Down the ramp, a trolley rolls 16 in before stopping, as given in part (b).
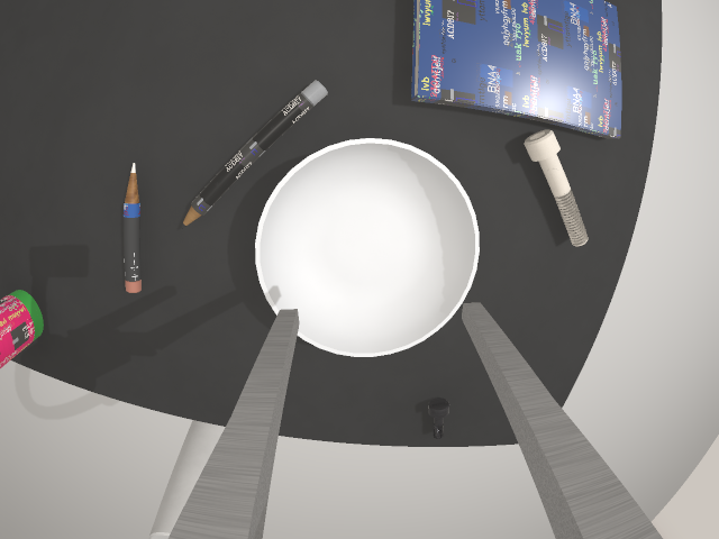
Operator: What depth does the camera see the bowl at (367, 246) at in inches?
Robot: 9.7
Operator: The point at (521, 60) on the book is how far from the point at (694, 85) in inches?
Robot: 75.2
